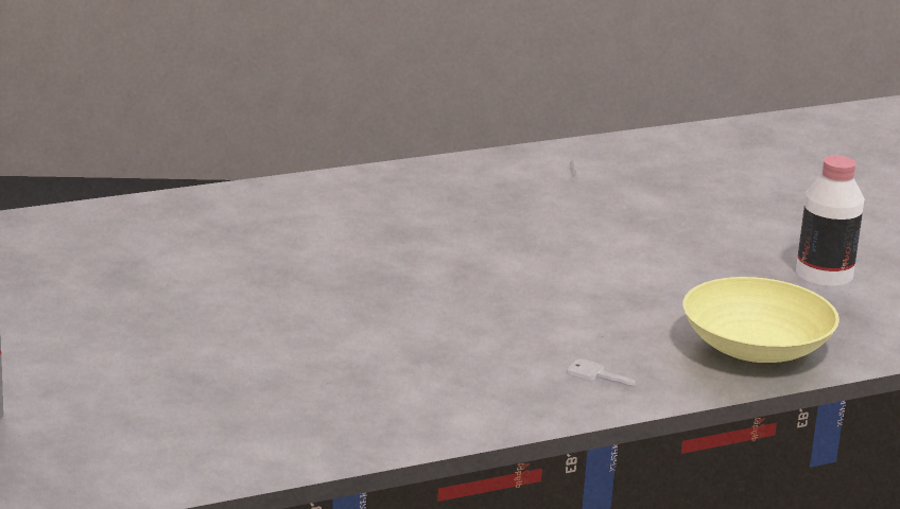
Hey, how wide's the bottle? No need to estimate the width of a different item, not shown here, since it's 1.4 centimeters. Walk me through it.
Distance from the camera ~ 209.2 cm
Edges: (802, 216), (860, 224)
Apparent span = sqrt((860 - 802)**2 + (224 - 216)**2) = 59 px
Focal length ~ 2240 px
Physical span = distance from the camera * apparent span / focal length = 209.2 * 59 / 2240 = 5.5 cm
